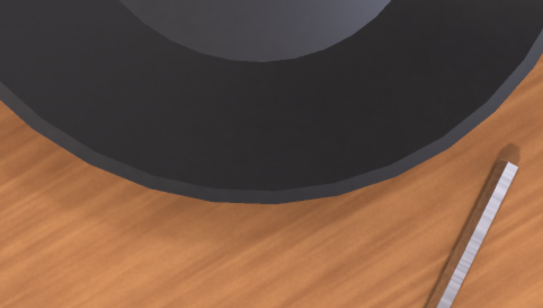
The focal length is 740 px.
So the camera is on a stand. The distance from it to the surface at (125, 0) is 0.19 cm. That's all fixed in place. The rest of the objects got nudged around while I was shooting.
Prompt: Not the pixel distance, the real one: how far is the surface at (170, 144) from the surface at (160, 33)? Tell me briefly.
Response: The distance is about 0.032 m.

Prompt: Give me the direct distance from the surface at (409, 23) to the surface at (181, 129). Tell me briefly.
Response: My estimate is 0.064 m.

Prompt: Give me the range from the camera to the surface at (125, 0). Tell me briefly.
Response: It looks closer to 0.187 m, so I'd double-check that 0.19 cm.

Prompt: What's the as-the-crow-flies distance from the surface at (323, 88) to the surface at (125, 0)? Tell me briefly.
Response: It's about 0.054 m.

